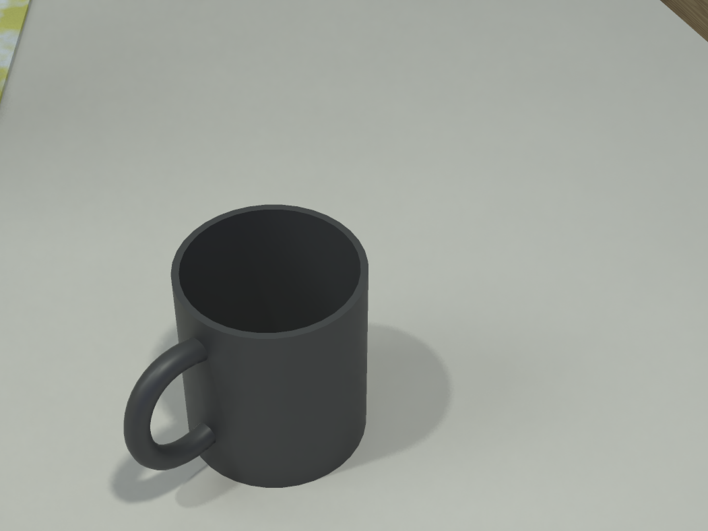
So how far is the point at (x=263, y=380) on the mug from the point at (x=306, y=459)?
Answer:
They're about 5.1 centimeters apart.
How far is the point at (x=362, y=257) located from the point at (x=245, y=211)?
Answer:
Roughly 5.4 centimeters.
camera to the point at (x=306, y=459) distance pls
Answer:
It's roughly 54.8 centimeters from the lens.
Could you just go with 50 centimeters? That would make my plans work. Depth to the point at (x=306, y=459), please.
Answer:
Its depth is about 54.8 centimeters.
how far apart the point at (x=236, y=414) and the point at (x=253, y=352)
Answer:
Roughly 3.7 centimeters.
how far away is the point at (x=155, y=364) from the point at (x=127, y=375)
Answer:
It comes to 10.1 centimeters.
